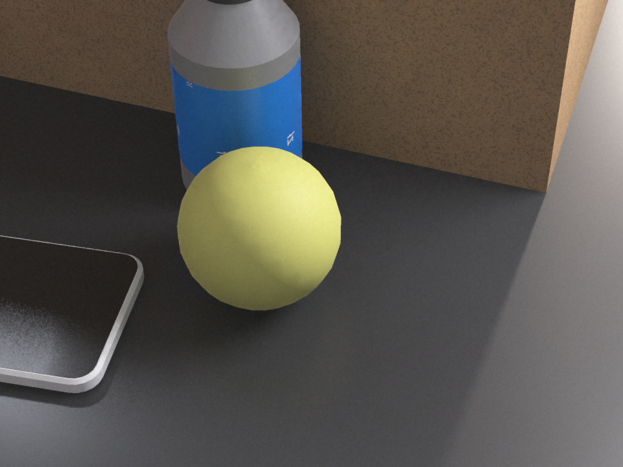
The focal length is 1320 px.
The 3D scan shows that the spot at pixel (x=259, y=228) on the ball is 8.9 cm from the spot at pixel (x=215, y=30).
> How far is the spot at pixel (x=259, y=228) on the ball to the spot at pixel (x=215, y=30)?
The stated value is 8.9 cm.
